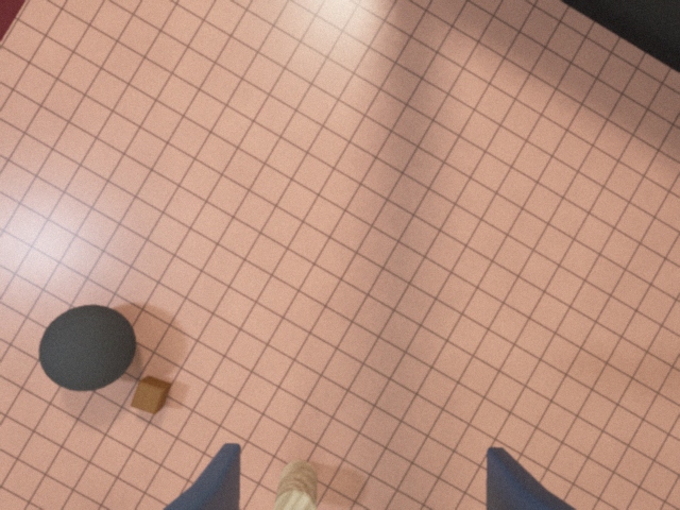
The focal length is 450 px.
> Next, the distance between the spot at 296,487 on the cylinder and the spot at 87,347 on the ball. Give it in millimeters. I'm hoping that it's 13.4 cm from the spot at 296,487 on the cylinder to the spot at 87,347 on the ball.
187 millimeters
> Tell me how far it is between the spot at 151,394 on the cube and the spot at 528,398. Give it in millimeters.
323 millimeters
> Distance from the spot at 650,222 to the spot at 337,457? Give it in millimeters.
349 millimeters
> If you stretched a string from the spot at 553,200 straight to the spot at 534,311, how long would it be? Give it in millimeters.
101 millimeters
